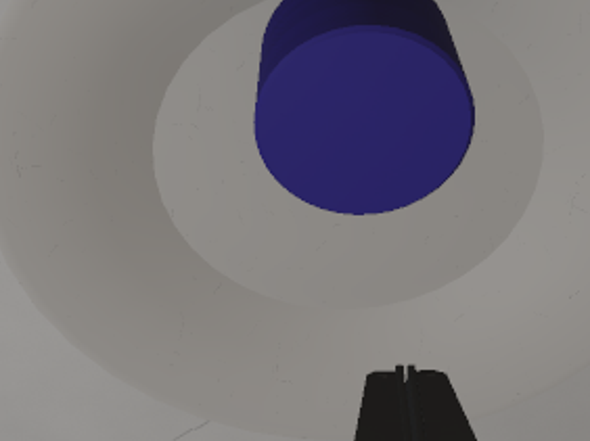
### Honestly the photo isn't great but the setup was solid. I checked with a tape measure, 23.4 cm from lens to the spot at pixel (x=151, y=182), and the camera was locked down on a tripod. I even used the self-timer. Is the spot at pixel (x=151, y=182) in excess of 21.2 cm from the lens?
Yes

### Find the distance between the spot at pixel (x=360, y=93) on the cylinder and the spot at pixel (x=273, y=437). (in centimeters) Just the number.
18.1

